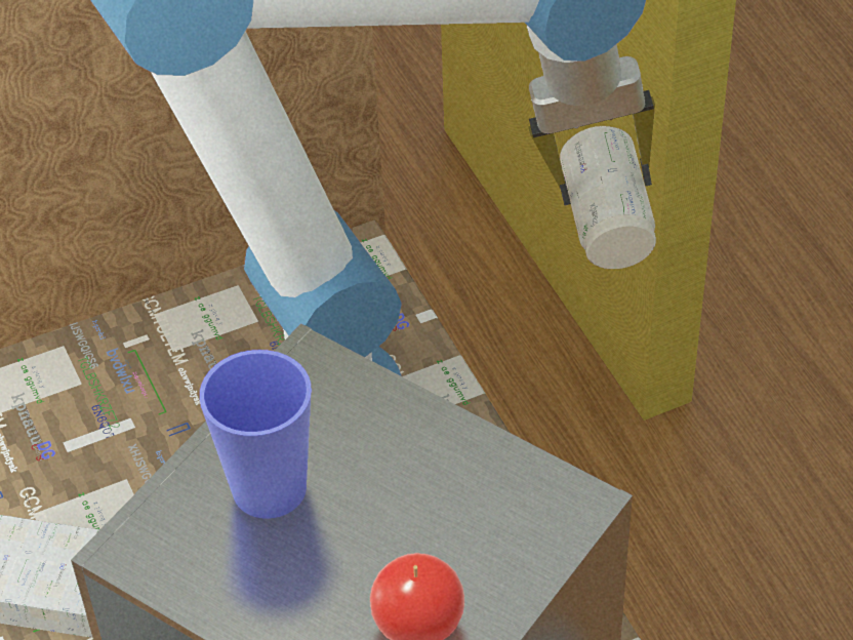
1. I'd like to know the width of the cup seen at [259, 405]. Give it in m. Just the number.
0.06
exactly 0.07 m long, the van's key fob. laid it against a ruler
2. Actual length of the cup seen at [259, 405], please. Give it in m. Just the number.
0.12
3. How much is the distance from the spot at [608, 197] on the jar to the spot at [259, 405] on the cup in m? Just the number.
0.68
